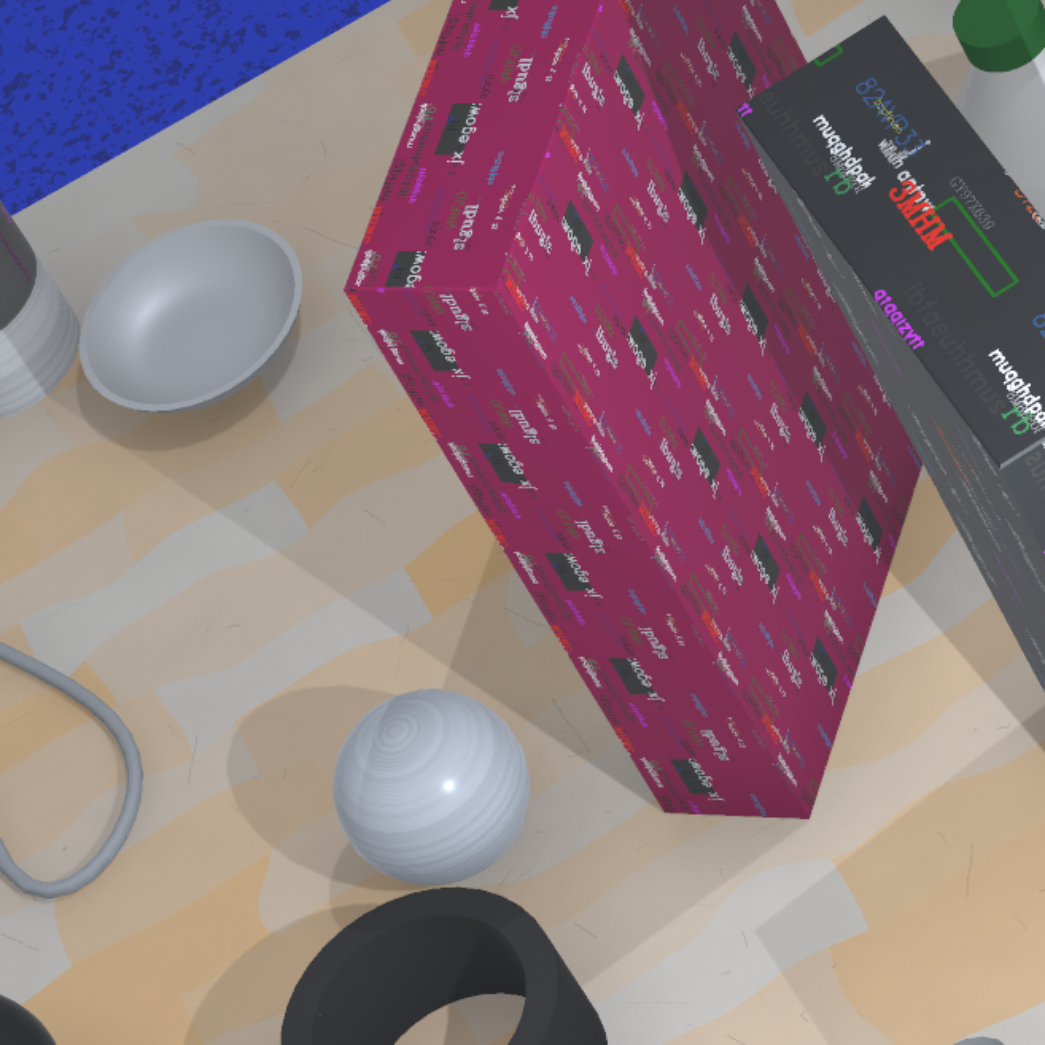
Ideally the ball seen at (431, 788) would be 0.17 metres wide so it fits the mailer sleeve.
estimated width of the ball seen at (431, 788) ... 0.07 metres.
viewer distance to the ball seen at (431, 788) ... 2.37 metres.
